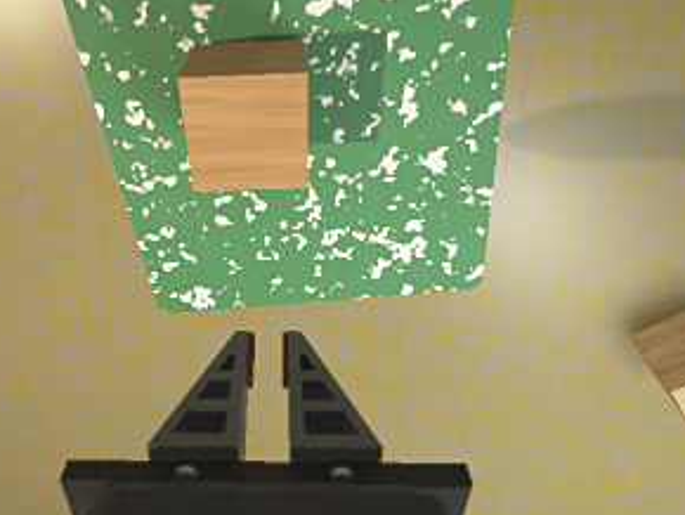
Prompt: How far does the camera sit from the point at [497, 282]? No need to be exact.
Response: It's about 15 inches away.

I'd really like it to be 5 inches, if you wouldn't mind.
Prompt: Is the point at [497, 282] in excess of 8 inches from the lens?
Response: Yes

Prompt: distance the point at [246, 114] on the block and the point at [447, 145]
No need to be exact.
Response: Estimated: 5 inches.

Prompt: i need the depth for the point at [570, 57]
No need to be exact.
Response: It's roughly 11 inches from the lens.

